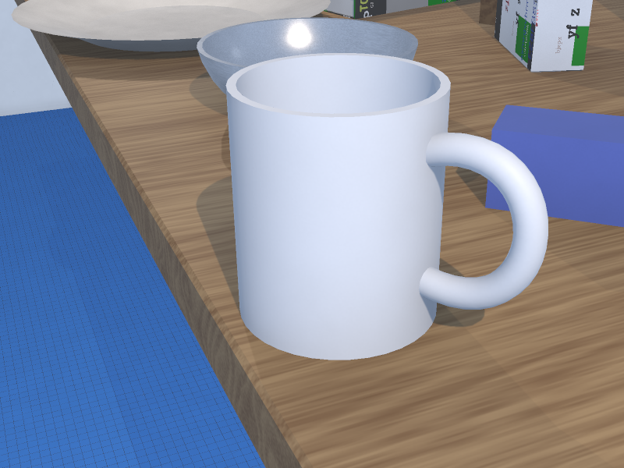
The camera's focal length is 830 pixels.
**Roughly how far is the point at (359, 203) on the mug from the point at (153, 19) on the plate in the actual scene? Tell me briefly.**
Looks like 50.4 cm.

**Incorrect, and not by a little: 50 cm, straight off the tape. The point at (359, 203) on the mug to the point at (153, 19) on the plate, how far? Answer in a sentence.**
It's 50 cm, as stated.

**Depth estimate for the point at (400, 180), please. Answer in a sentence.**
That's 23.8 cm.

